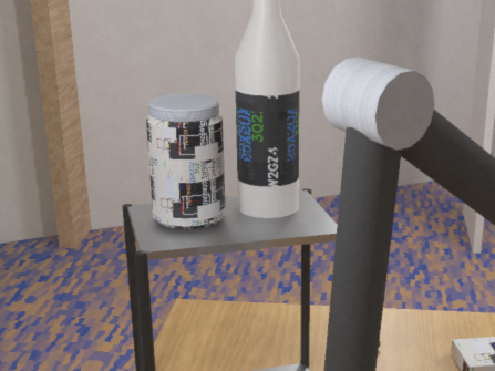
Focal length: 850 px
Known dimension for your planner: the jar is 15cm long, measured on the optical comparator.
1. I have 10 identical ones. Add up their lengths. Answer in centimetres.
150cm
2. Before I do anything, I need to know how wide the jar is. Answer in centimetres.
Roughly 8.1cm
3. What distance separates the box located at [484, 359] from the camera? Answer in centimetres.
Roughly 119.3cm
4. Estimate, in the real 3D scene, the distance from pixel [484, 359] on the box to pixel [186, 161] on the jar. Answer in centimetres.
Roughly 52.2cm
